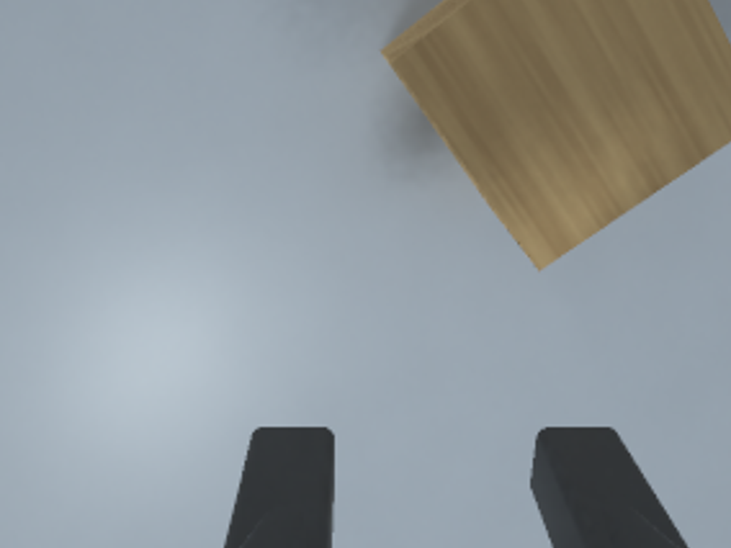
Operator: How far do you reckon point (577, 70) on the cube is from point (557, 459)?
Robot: ~4.9 cm
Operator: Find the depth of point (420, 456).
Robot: ~14.9 cm
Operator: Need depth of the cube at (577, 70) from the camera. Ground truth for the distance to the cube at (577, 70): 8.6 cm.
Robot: 8.6 cm
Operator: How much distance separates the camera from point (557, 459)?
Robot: ~7.4 cm
